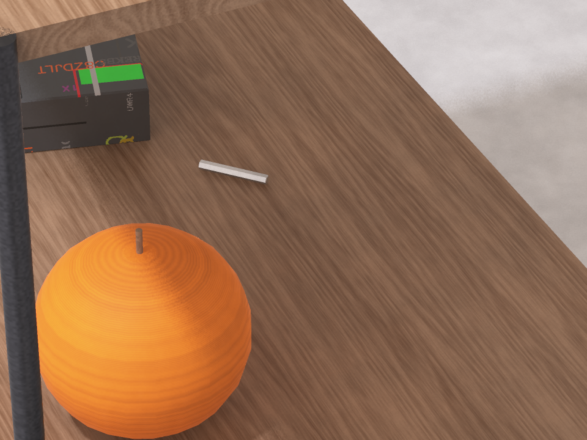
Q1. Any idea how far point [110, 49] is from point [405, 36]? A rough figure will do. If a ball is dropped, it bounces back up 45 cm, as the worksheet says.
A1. About 60 cm

